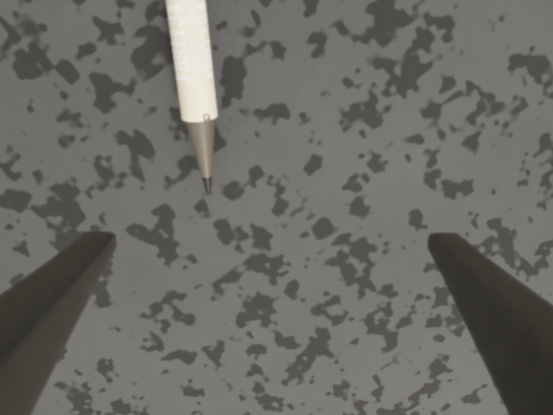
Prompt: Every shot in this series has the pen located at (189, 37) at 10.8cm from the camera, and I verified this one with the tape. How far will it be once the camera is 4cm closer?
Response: 6.8cm

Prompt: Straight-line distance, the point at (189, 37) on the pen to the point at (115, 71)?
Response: 2.1cm

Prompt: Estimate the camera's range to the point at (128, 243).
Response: 13.4cm

